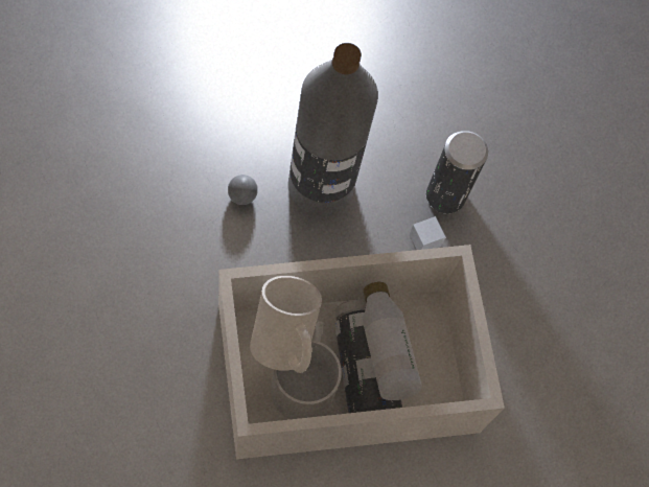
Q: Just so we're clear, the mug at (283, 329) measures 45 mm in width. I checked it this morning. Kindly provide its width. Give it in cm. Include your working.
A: Real span = 4.5 cm (your figure)
So the width is 4.5 cm.
